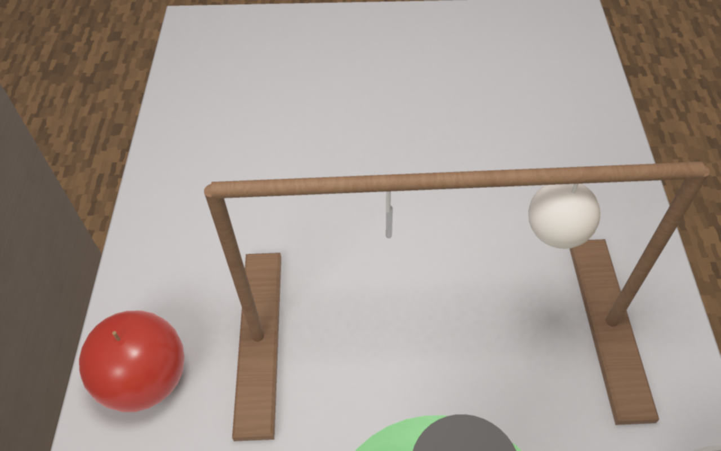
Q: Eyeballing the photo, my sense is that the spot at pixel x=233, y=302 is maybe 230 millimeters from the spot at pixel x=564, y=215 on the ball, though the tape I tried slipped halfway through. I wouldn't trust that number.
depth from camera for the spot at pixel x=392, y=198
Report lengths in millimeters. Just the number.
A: 635
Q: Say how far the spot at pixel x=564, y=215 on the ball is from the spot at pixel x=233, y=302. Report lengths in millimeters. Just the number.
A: 292
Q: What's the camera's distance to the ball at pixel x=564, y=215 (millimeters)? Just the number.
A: 402
